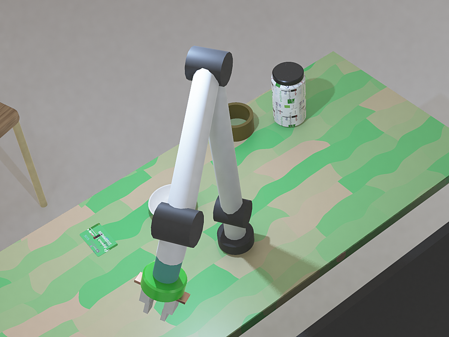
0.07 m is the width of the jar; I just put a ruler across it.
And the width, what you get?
0.07 m
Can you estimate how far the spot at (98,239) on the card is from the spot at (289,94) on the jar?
0.49 m
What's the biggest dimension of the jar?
0.14 m
